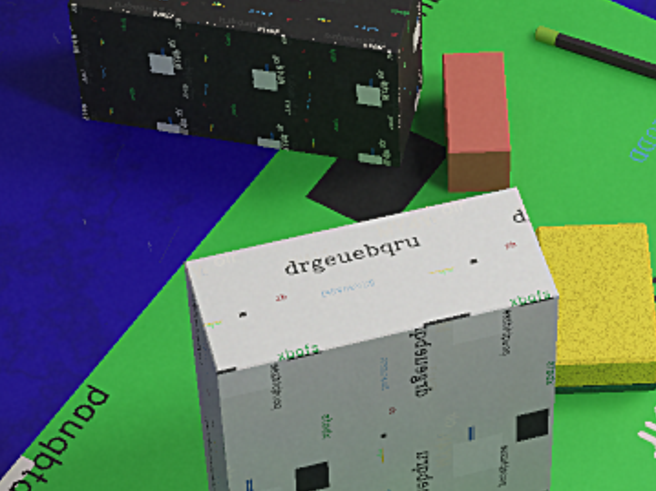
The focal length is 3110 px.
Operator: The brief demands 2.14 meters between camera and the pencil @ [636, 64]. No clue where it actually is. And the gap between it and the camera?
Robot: Looks like 1.72 meters.
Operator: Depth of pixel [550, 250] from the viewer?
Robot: 1.61 meters.
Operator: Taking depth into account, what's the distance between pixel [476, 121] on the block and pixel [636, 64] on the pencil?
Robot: I get 0.11 meters.
